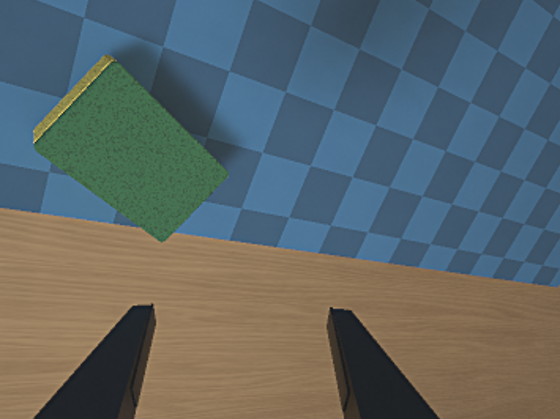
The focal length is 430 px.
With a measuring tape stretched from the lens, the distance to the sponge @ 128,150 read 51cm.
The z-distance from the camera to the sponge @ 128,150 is 51cm.
